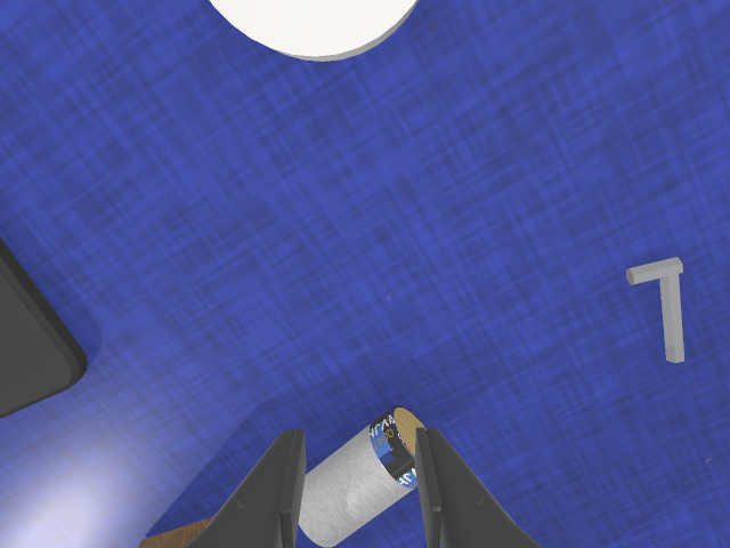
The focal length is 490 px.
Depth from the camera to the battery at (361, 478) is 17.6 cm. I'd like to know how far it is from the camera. 17.6 cm.
